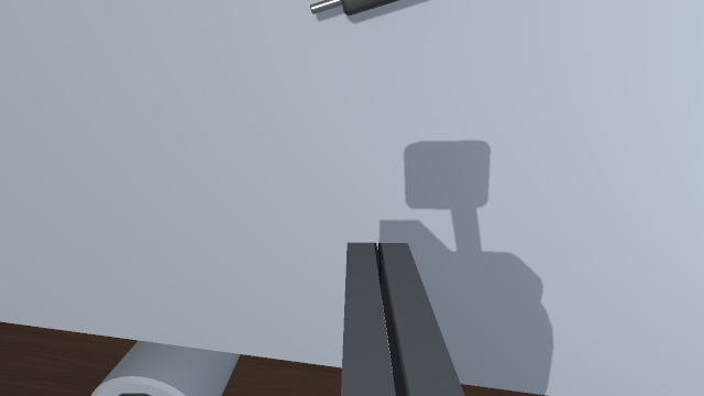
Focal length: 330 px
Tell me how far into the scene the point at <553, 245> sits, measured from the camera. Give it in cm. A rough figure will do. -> 21
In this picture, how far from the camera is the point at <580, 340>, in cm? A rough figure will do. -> 24
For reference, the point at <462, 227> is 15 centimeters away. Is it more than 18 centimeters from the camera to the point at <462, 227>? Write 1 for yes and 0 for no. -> 0
